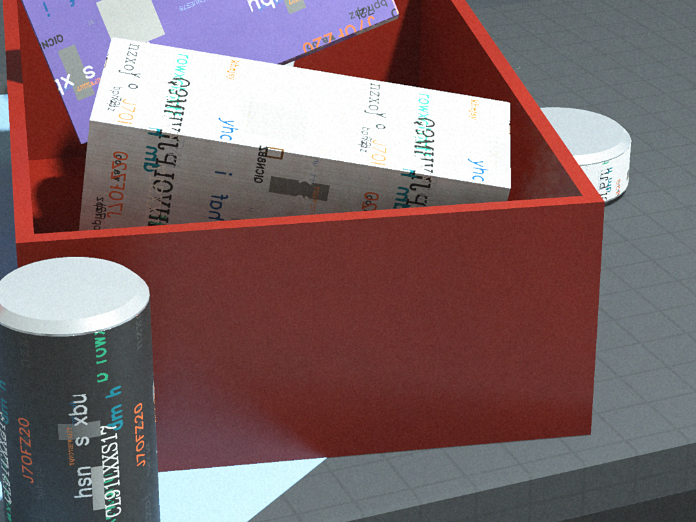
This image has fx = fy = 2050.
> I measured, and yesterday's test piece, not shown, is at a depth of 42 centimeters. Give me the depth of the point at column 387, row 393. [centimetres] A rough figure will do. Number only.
94
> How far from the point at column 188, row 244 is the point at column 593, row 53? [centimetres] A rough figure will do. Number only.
62
